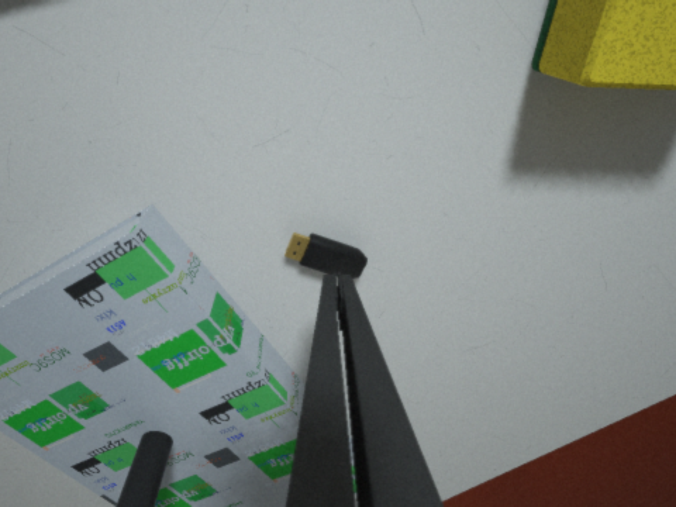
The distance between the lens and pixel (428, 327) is 26 cm.
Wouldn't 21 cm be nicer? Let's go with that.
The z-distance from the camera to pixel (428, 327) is 26 cm.
